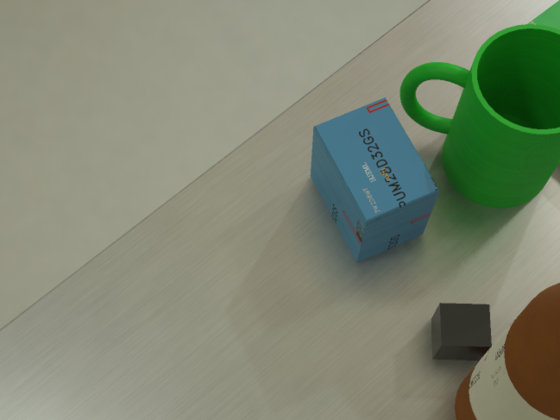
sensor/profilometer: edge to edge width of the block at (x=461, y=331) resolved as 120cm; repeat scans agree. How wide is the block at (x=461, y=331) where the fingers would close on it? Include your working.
120cm can't be right, so I'll go by the picture.
Depth ≈ 47.3 cm
Endpoints: (431, 331), (490, 331)
Apparent span = 490 - 431 = 59 px
Focal length ≈ 810 px
Actual span = depth * apparent span / focal length = 47.3 * 59 / 810 = 3.4 cm
